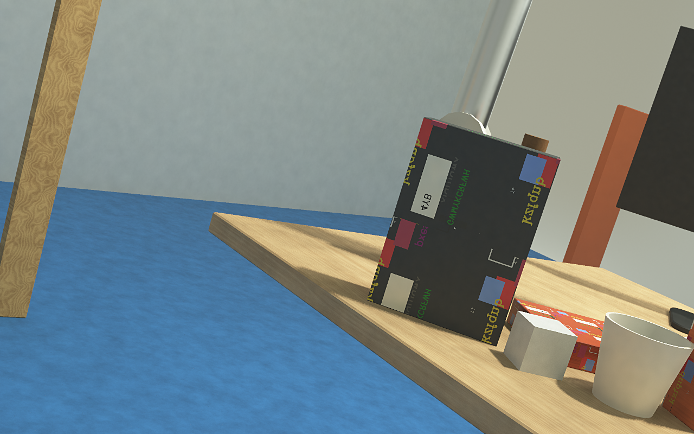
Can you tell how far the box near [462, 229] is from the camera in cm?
93.8 cm
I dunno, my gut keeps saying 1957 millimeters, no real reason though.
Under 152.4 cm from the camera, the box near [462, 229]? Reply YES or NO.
YES
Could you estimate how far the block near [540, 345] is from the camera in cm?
87.7 cm
